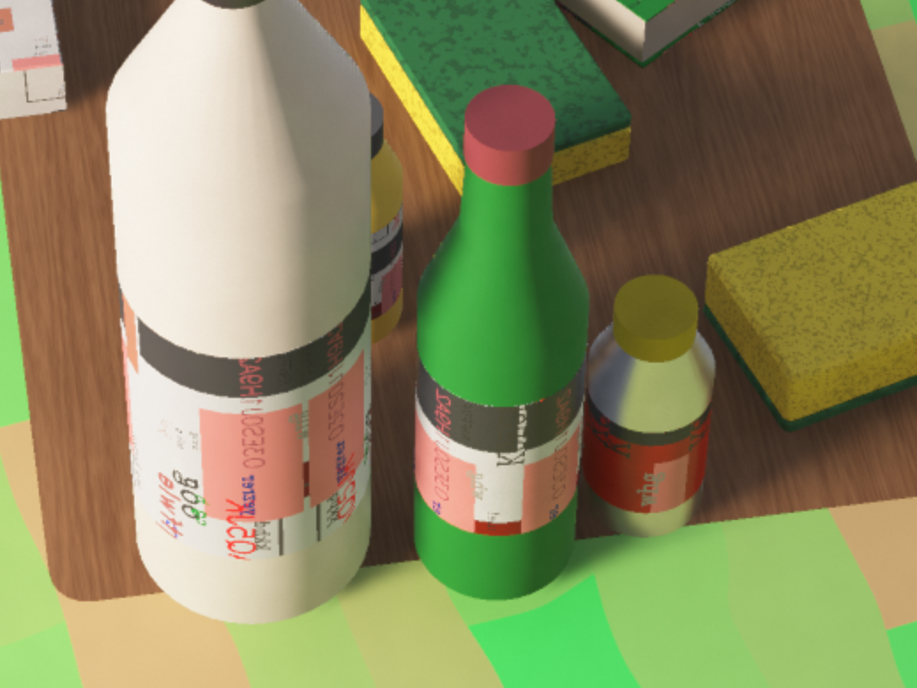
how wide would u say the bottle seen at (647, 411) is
I'd put it at 0.04 metres.

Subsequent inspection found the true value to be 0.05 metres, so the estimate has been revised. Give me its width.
0.05 metres wide.

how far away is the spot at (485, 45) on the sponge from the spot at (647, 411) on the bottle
I get 0.27 metres.

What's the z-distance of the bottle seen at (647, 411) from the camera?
The depth is 1.55 metres.

